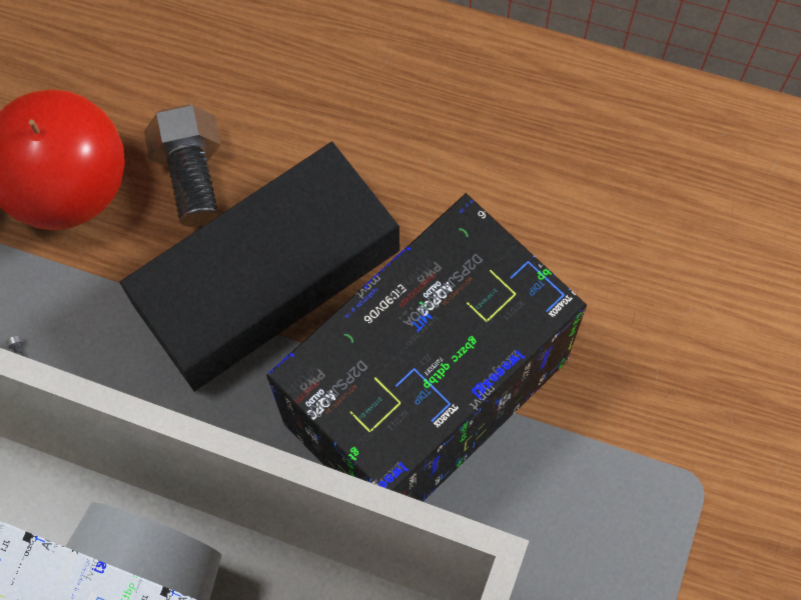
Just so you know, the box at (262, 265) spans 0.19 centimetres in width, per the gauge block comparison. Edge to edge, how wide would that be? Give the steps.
0.19 centimetres can't be right, so I'll go by the picture.
Distance ≈ 67.8 cm
Opposite edges: (228, 210), (301, 317)
Apparent size = sqrt((301 - 228)^2 + (317 - 210)^2) = 130 px
Focal length ≈ 1430 px
Physical size = distance * apparent size / focal length = 67.8 * 130 / 1430 = 6.2 cm
